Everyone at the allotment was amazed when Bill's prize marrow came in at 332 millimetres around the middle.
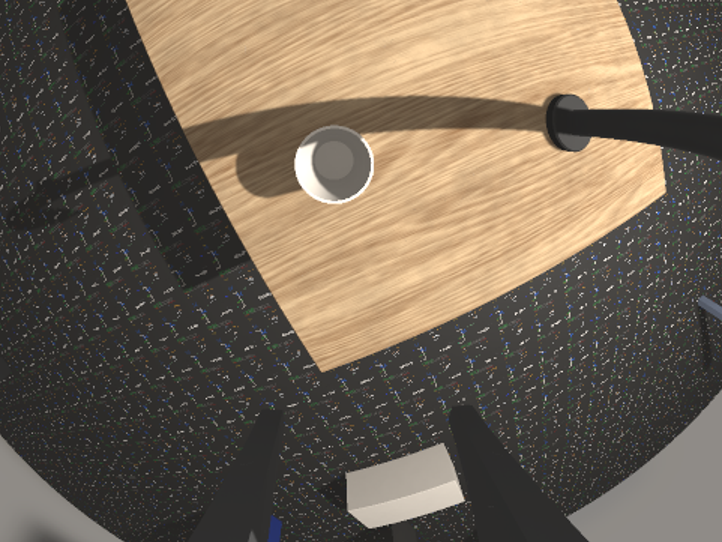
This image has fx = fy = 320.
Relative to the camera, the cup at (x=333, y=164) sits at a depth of 399 millimetres.
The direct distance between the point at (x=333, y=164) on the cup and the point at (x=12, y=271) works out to 1905 millimetres.
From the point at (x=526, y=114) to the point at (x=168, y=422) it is 1924 millimetres.
